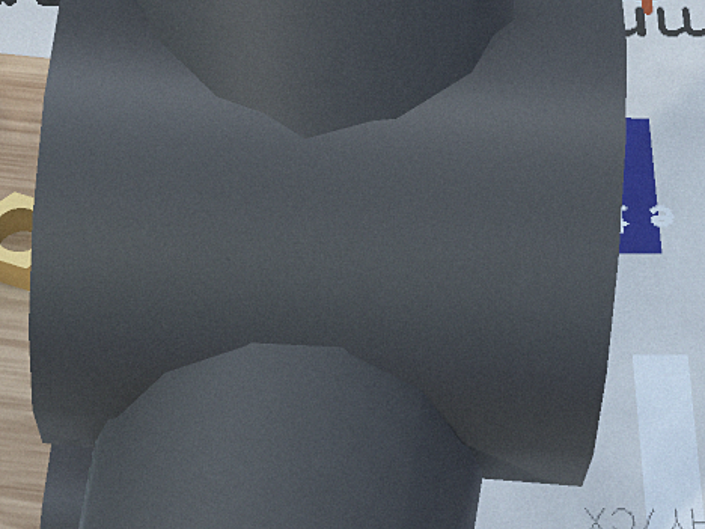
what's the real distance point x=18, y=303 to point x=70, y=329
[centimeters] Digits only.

50.3

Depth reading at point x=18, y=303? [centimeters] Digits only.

84.1

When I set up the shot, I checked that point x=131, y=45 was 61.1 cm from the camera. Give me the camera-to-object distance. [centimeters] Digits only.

61.1

